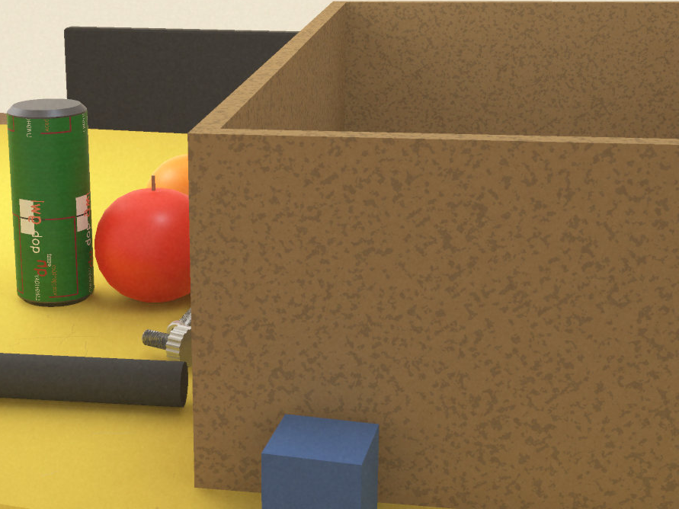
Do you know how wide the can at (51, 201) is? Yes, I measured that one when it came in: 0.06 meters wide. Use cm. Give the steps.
Real span ≈ 6.0 cm (your figure)
Answer: 6.0 cm
